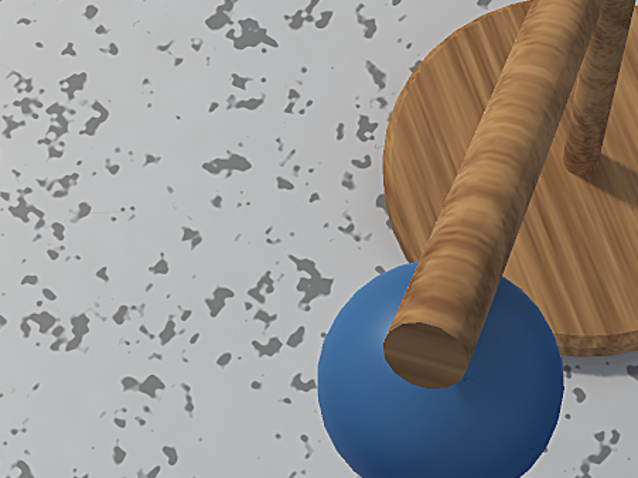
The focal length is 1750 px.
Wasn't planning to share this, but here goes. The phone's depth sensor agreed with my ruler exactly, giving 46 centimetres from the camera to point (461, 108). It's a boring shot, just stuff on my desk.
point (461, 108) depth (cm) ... 46
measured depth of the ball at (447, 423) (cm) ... 20.5
